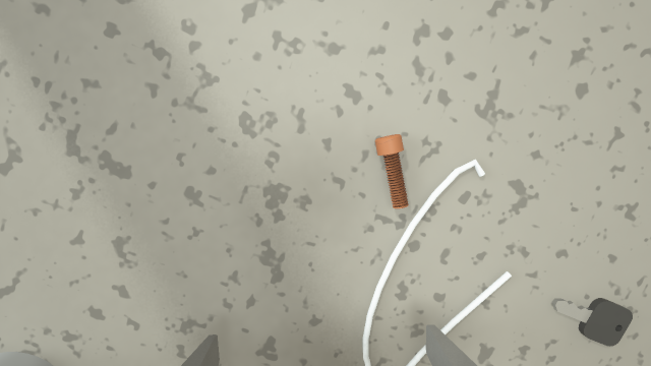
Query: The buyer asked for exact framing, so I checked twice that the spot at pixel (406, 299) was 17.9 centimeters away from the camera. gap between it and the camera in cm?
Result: 17.9 centimetres
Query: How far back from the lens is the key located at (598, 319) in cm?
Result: approximately 18.3 centimetres
